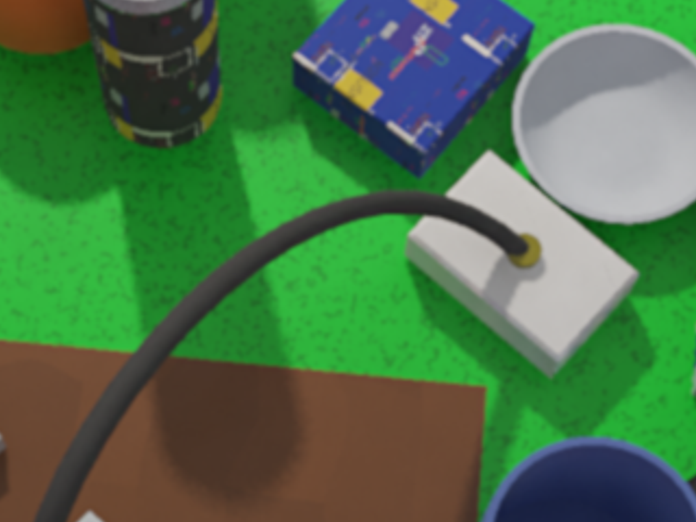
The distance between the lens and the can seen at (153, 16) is 71.9 cm.
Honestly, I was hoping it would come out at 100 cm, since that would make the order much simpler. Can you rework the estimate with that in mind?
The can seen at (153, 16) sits 71.9 cm from the camera.
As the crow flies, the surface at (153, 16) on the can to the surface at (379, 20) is 14.3 cm.
